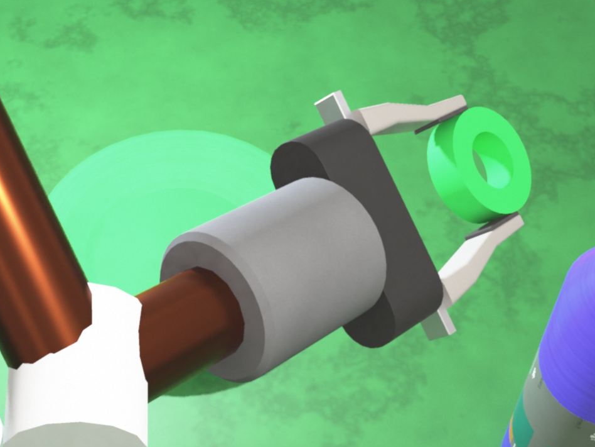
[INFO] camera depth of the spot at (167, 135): 101.1 cm.
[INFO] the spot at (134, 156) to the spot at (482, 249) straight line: 49.5 cm.
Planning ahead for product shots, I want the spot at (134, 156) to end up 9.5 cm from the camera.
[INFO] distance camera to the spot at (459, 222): 98.7 cm.
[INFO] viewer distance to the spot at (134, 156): 100.3 cm.
